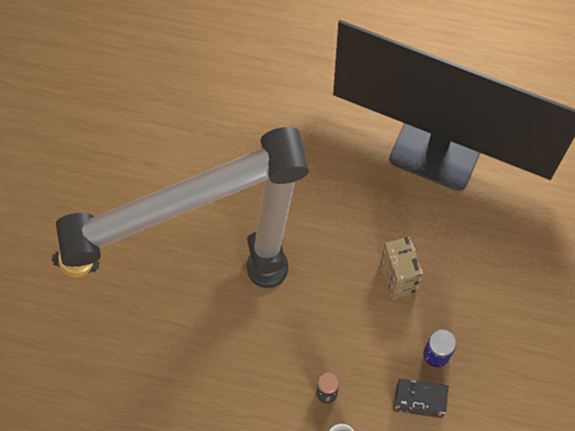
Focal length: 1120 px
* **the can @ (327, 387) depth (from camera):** 266 centimeters.
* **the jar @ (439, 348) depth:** 270 centimeters.
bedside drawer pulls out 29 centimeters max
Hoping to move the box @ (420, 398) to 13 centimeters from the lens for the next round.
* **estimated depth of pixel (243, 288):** 289 centimeters.
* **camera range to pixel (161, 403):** 278 centimeters.
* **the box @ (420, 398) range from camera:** 270 centimeters.
